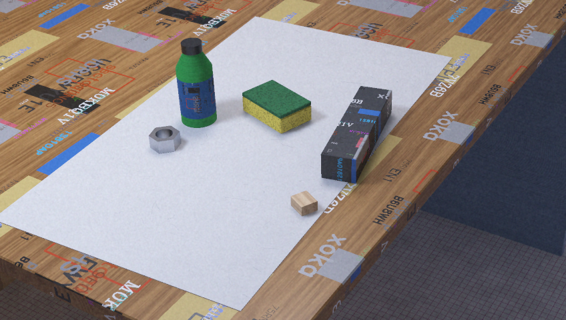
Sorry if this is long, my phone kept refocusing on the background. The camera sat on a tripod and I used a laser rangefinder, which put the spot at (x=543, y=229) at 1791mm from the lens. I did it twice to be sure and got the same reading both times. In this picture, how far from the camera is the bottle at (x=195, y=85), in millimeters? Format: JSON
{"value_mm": 1106}

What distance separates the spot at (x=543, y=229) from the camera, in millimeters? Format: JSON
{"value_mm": 1791}

